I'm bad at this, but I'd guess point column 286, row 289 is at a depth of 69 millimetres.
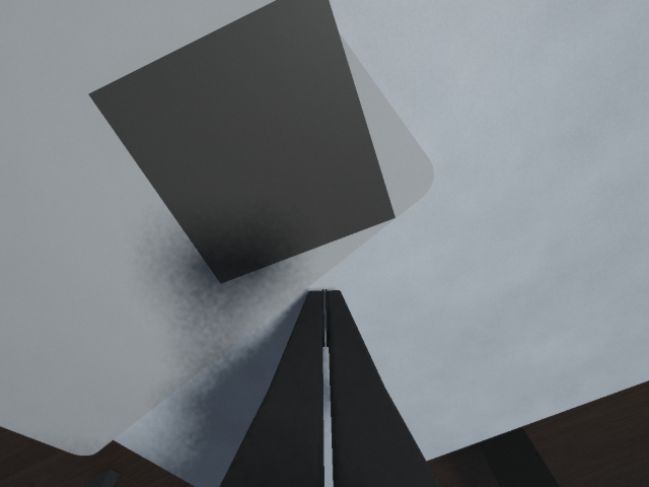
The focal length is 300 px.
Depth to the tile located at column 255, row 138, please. 102 millimetres
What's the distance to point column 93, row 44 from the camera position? 89 millimetres
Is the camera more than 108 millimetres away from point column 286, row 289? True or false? true
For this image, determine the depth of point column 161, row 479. 1306 millimetres
